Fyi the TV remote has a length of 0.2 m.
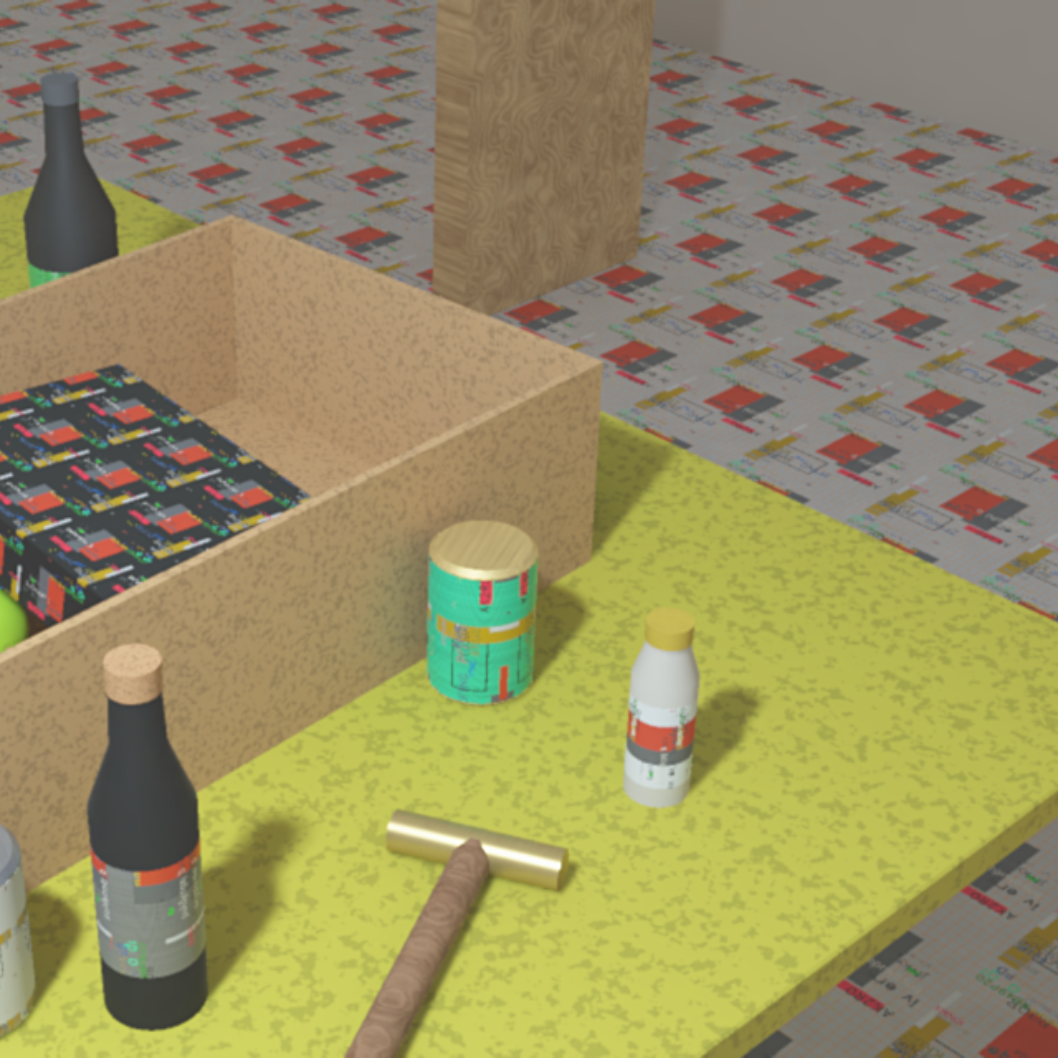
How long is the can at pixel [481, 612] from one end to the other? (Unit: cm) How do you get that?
Depth ≈ 143.1 cm
Endpoints: (480, 705), (484, 521)
Size in pixels = sqrt((484 - 480)^2 + (705 - 521)^2) = 184 px
Focal length ≈ 2090 px
Actual size = depth * size in pixels / focal length = 143.1 * 184 / 2090 = 12.6 cm
